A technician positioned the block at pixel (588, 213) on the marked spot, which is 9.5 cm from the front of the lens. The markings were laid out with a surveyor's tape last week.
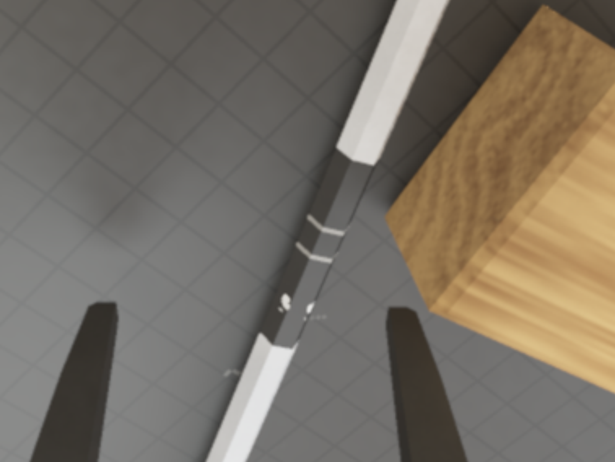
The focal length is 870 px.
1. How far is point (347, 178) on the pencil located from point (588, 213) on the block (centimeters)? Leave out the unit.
2.8
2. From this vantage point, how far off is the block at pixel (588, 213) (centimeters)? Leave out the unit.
9.5
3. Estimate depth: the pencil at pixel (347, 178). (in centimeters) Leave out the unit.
10.8
